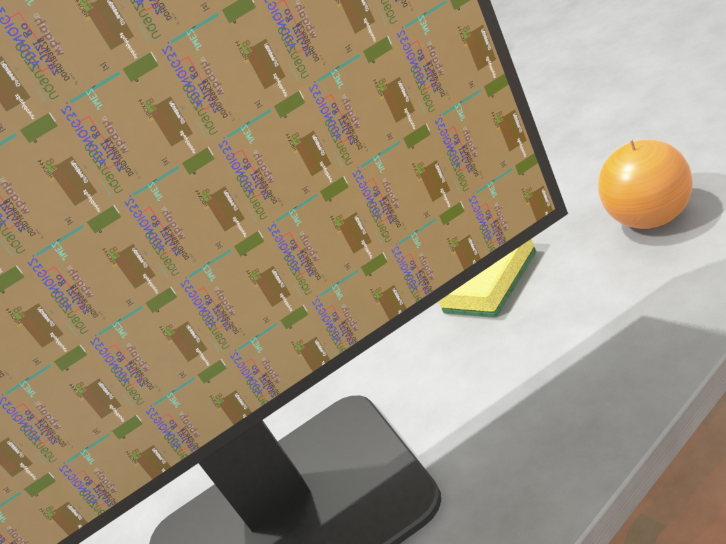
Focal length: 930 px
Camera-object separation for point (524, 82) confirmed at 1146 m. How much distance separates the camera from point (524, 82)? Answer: It looks closer to 1146 millimeters, so I'd double-check that 1146 m.
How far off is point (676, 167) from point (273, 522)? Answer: 444 millimeters
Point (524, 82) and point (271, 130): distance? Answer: 623 millimeters
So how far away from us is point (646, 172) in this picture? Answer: 785 millimeters
